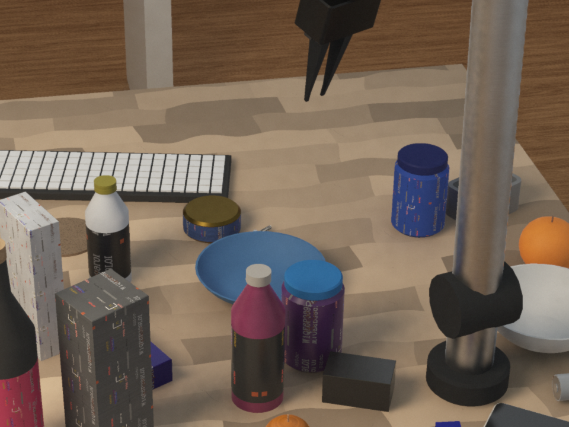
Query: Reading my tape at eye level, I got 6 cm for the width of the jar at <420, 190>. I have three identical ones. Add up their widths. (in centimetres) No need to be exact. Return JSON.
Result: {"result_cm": 18}
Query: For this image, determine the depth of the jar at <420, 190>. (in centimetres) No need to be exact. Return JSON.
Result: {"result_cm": 160}
